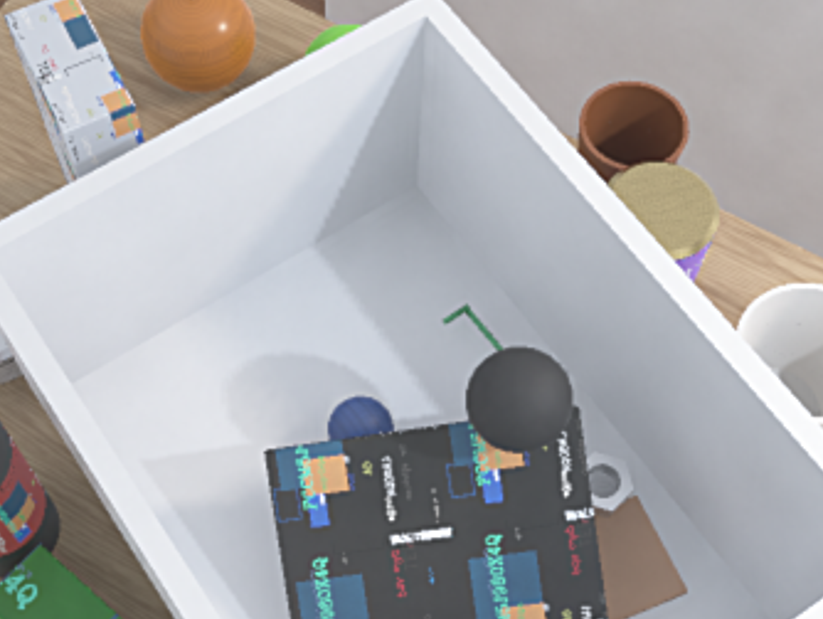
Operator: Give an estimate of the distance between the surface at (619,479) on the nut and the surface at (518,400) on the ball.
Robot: About 135 millimeters.
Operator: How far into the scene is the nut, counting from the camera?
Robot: The camera is 765 millimeters from the nut.
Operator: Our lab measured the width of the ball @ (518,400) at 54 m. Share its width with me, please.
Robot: I think there's been a mix-up: it looks like 54 millimeters, not 54 m.
